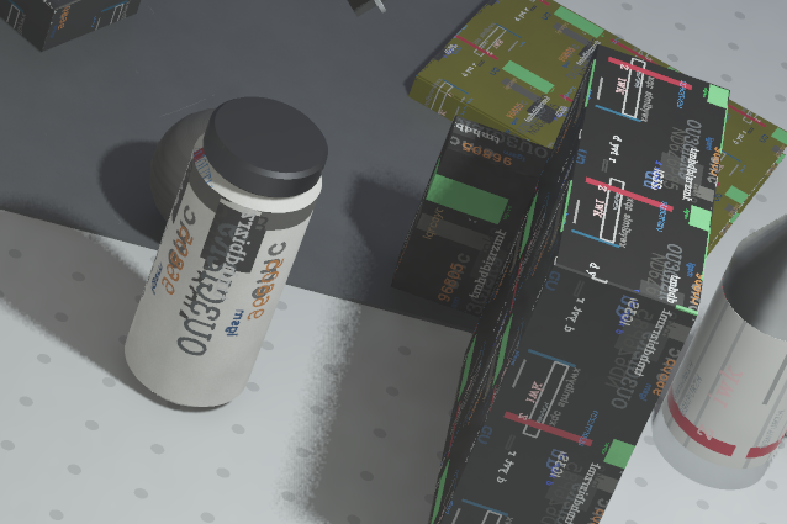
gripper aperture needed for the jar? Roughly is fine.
~6 cm
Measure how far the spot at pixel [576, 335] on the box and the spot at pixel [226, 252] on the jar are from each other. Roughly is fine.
~18 cm
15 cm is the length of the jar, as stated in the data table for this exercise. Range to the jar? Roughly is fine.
~171 cm
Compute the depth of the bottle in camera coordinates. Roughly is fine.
~179 cm
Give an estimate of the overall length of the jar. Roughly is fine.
15 cm
